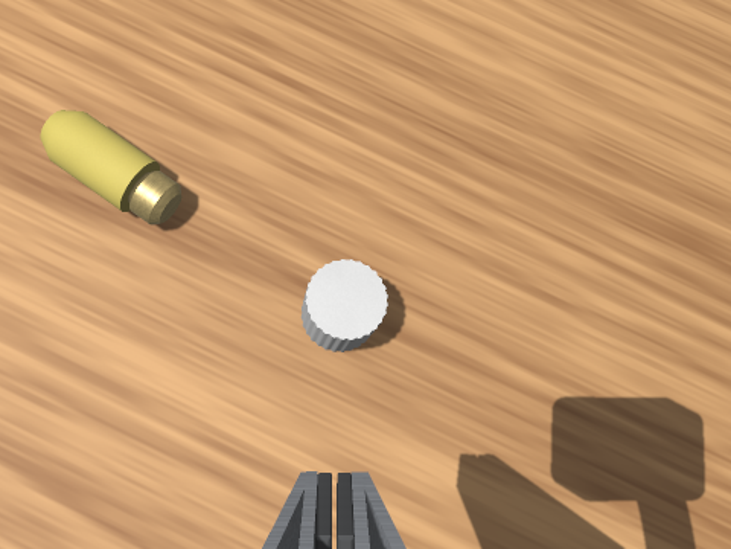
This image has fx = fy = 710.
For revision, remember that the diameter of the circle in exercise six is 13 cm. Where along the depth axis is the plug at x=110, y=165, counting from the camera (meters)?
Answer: Roughly 0.247 metres.
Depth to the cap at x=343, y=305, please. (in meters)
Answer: Roughly 0.243 metres.
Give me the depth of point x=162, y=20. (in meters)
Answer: Roughly 0.29 metres.
